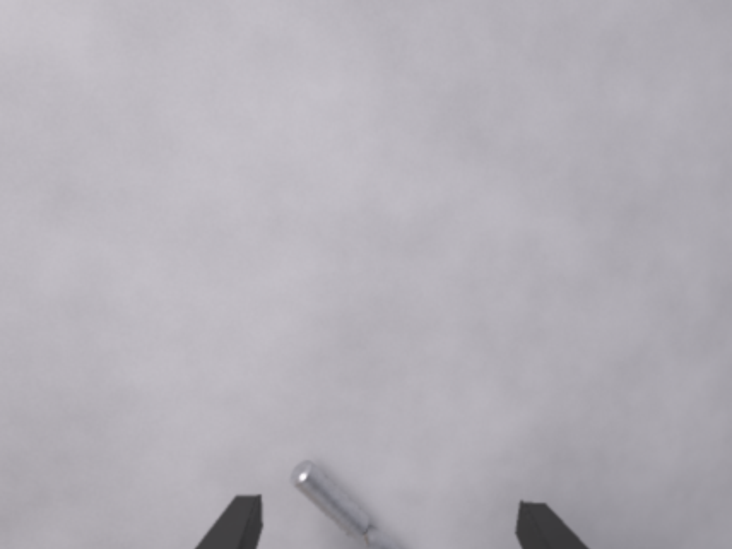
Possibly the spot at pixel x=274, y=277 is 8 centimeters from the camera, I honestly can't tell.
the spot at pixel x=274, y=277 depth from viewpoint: 15 centimeters
